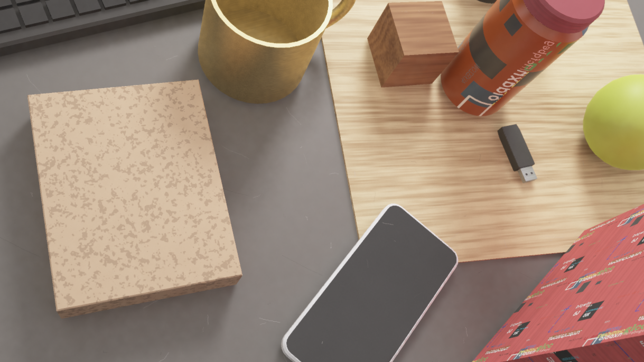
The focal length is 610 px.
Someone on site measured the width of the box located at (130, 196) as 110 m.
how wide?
Roughly 114 mm. The 110 m figure must have the wrong number or unit.

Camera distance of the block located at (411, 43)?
468 mm

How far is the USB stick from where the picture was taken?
507 mm

